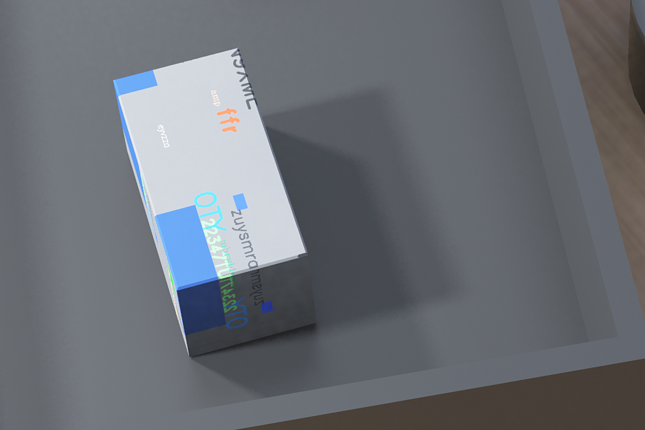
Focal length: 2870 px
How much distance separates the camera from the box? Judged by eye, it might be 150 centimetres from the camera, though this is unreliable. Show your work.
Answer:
True size ~ 5.4 cm
Edge pixels: (149, 221), (283, 180)
Apparent size = sqrt((283 - 149)**2 + (221 - 180)**2) = 140 px
Distance = focal length * true size / apparent size = 2870 * 5.4 / 140 = 110.7 cm
